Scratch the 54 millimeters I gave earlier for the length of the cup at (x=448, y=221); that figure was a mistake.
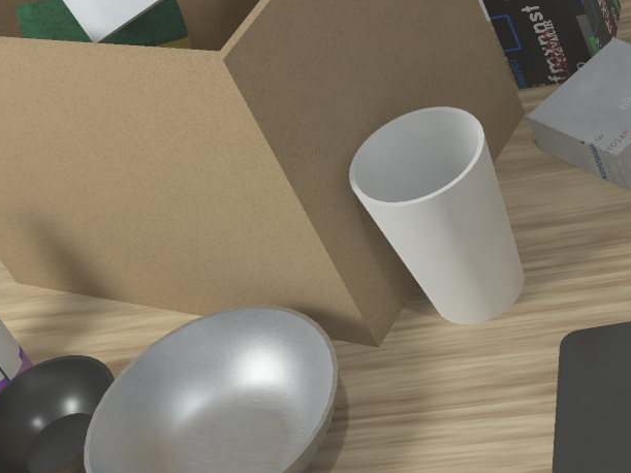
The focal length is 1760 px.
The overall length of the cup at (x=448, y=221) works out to 123 millimeters.
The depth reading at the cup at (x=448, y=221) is 941 millimeters.
